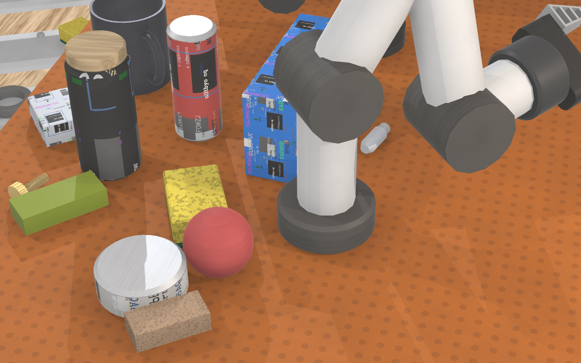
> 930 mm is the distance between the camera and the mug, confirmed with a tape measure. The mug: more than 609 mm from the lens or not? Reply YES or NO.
YES.
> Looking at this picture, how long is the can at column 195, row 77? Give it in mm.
105
